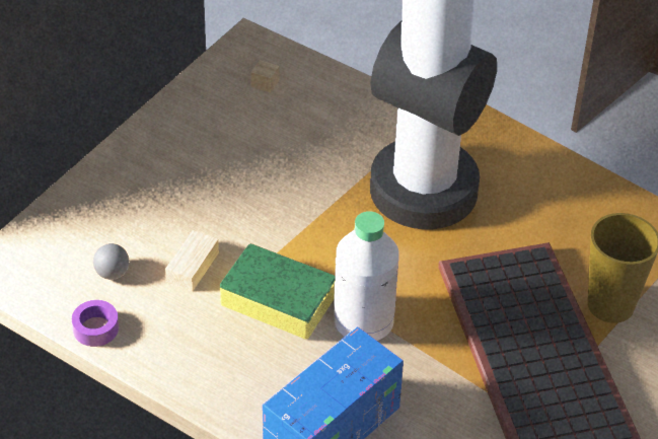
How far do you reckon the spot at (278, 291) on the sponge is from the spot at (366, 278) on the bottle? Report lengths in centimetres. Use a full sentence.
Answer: The 3D distance between the spot at (278, 291) on the sponge and the spot at (366, 278) on the bottle comes to 12 cm.
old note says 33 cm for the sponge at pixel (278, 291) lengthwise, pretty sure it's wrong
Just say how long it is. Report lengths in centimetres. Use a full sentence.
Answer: Along its longest axis, the sponge at pixel (278, 291) measures 11 cm.
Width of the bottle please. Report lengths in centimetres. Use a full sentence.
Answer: The bottle has a width of 6 cm.
